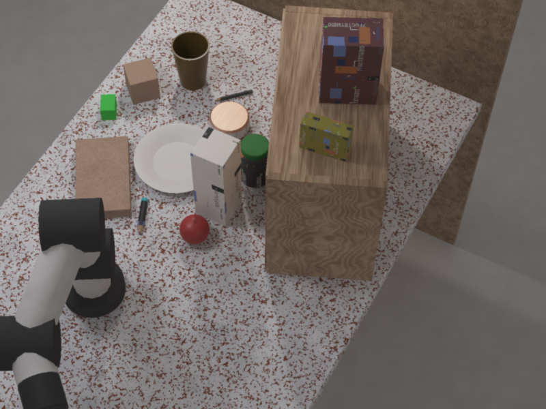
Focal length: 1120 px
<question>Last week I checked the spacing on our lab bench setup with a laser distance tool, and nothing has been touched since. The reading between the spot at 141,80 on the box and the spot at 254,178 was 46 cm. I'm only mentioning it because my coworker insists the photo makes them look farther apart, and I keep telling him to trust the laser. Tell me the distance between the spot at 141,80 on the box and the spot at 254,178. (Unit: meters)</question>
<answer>0.46 metres</answer>
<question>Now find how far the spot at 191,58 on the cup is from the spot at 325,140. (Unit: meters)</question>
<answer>0.86 metres</answer>
